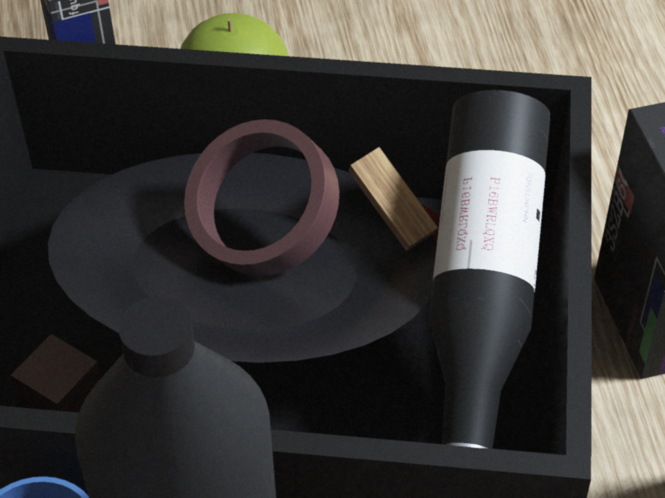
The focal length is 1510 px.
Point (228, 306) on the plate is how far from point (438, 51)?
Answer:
35.9 cm
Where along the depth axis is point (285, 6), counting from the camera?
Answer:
119.9 cm
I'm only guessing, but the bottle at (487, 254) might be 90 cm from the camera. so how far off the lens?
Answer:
86.5 cm
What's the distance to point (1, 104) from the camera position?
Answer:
100.3 cm
